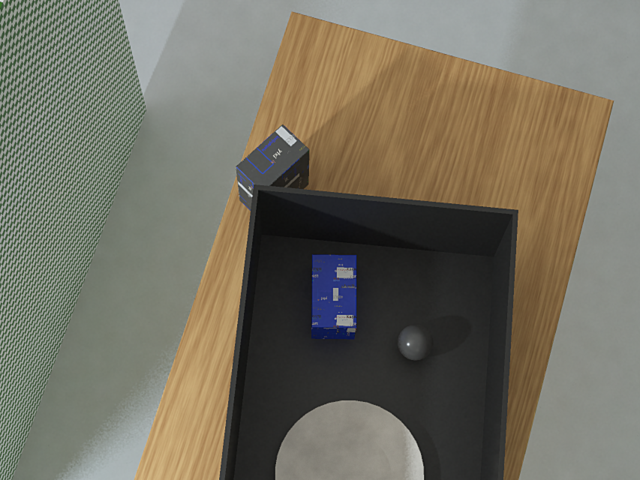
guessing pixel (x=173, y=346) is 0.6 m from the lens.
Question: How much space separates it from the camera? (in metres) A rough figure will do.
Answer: 3 m

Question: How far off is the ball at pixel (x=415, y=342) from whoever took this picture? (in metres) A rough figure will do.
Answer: 2.2 m

